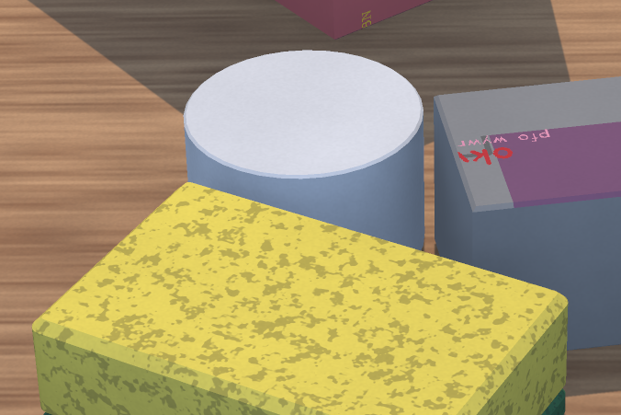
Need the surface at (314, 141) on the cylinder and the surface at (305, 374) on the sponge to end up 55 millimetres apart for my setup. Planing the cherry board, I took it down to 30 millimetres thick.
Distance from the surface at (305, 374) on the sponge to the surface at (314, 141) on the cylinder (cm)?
Straight line: 7.4 cm.
